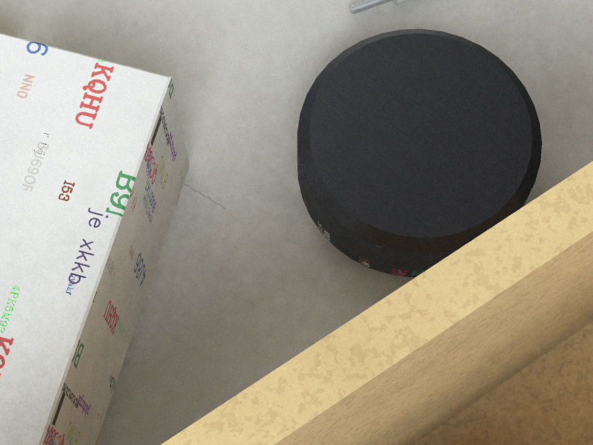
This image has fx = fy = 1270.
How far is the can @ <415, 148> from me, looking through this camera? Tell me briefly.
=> The can @ <415, 148> sits about 43.6 cm away.
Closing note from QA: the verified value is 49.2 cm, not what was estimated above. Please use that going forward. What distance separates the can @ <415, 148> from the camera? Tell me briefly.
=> The camera is 49.2 cm from the can @ <415, 148>.
